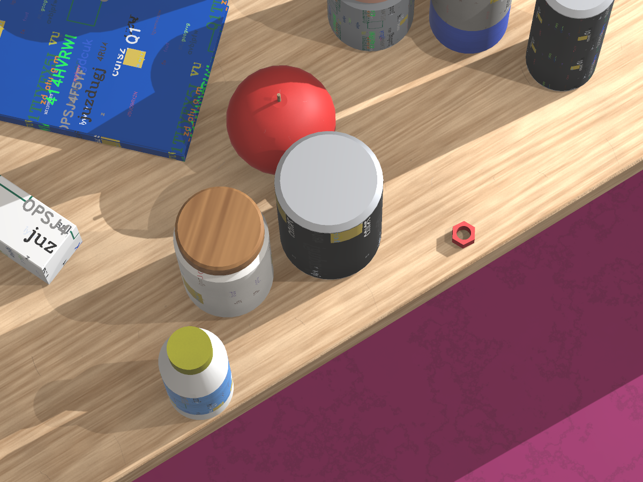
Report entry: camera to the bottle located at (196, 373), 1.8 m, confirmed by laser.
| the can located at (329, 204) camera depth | 1.8 m |
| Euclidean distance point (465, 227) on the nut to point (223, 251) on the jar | 0.3 m |
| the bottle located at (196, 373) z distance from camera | 1.8 m |
